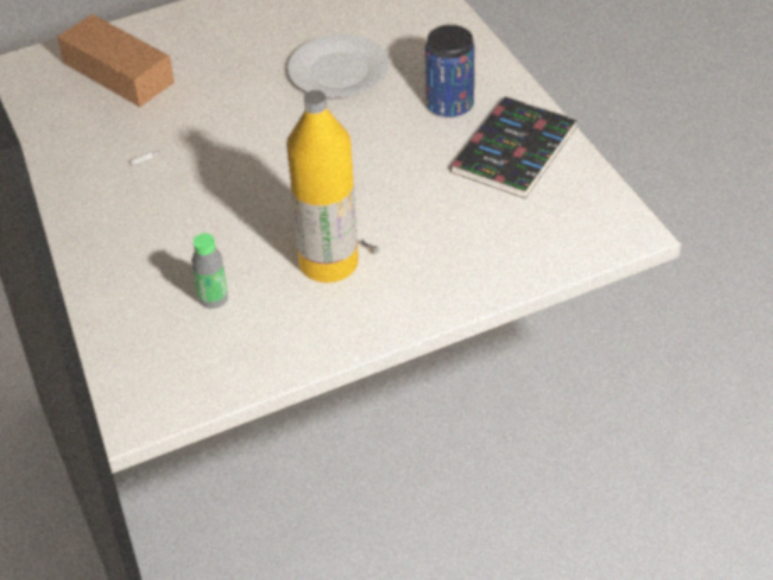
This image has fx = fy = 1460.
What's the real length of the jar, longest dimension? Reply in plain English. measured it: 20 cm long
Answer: The true length of the jar, not its pixel size, is 20 cm.
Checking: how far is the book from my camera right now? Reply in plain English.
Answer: The distance from the camera to the book is 310 cm.
